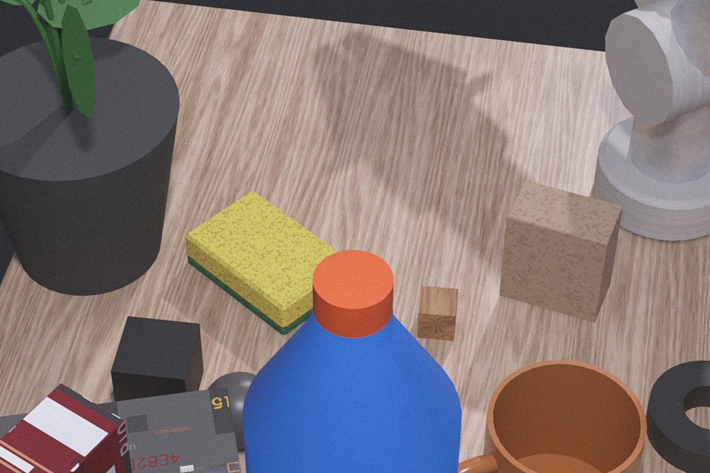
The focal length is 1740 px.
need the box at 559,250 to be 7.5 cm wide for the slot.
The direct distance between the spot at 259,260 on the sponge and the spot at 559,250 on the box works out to 17.9 cm.
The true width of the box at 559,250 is 6.7 cm.
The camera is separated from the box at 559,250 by 101.1 cm.
